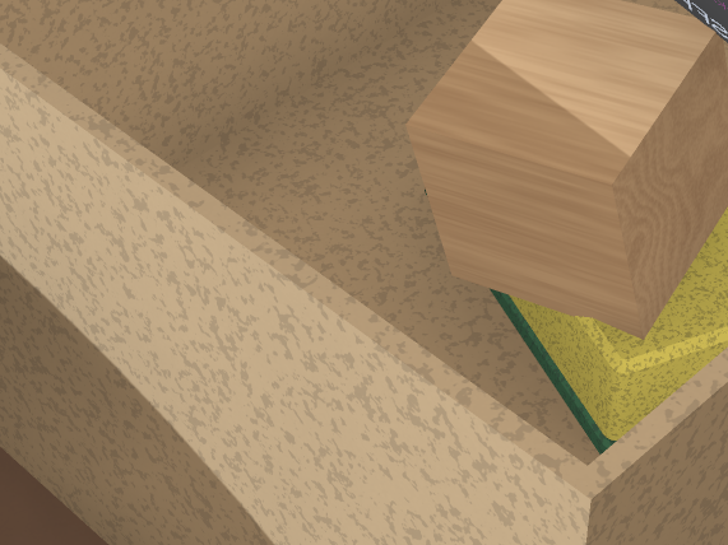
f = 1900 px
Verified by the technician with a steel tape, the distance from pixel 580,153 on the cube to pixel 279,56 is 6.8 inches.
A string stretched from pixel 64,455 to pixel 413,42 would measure 8.6 inches.
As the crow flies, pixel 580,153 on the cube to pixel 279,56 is 6.8 inches.
